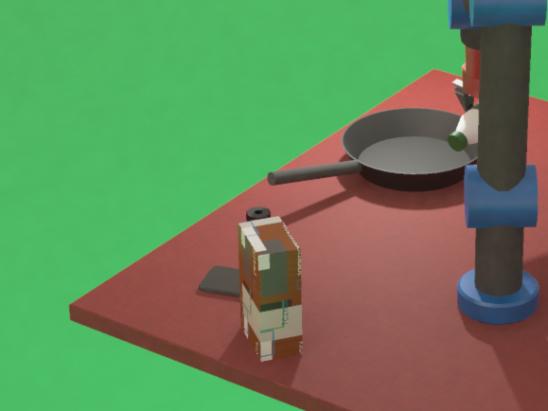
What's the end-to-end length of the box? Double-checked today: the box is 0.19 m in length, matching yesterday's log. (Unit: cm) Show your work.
Actual size: about 19.0 cm, as given
Answer: 19.0 cm
